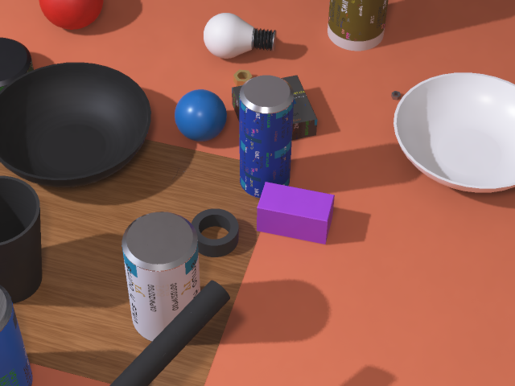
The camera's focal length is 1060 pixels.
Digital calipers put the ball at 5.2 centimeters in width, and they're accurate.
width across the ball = 5.2 centimeters.
